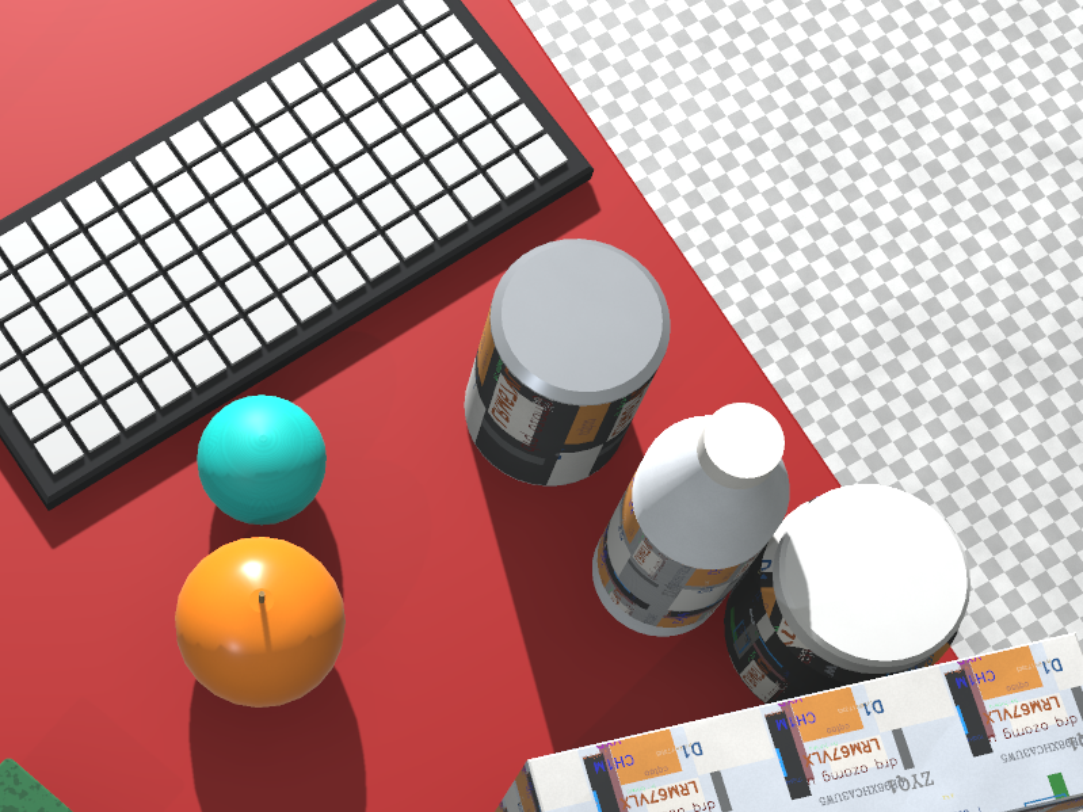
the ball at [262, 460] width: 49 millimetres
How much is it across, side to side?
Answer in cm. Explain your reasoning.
Real span ≈ 4.9 cm (given)
No estimate is needed, so the answer is 4.9 cm.
